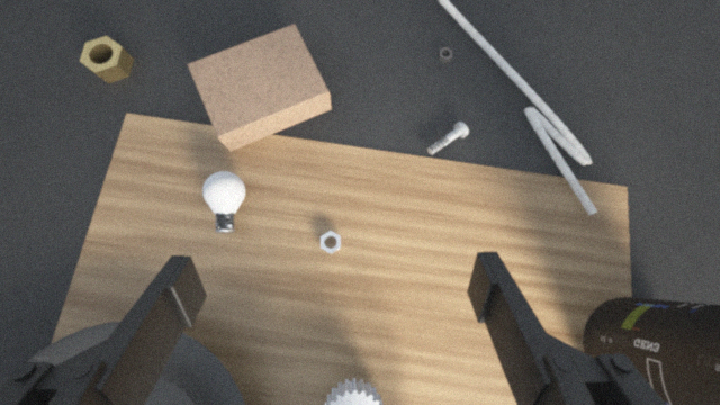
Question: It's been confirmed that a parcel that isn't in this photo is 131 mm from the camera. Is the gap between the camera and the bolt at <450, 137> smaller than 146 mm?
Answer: no

